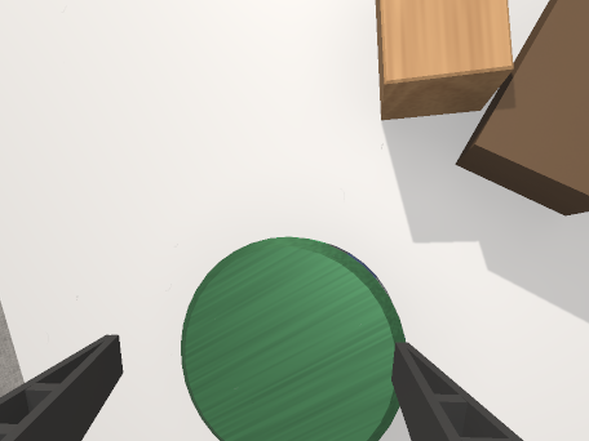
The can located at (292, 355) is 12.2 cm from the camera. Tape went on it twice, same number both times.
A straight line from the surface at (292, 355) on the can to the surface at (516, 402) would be 8.8 cm long.
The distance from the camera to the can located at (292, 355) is 12.2 cm.
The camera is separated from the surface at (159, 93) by 17.9 cm.
